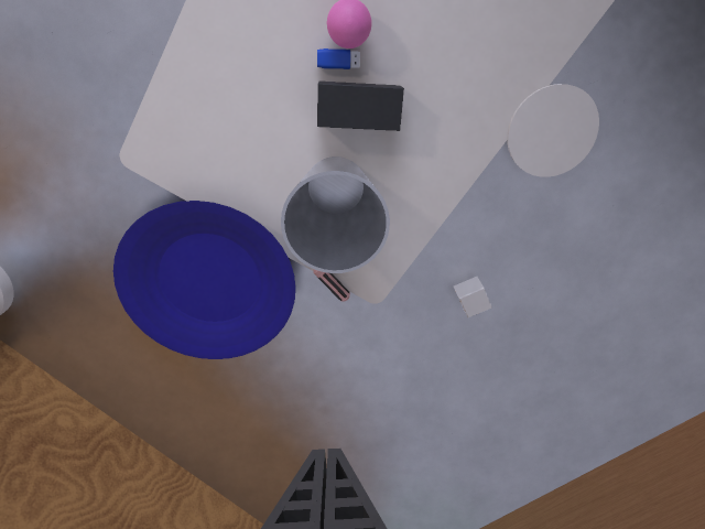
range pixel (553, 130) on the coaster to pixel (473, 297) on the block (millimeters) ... 193
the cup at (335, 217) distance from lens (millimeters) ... 493
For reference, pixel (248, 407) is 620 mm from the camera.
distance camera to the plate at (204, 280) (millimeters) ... 531
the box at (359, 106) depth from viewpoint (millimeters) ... 427
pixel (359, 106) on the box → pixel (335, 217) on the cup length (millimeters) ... 119
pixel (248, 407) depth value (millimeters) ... 620
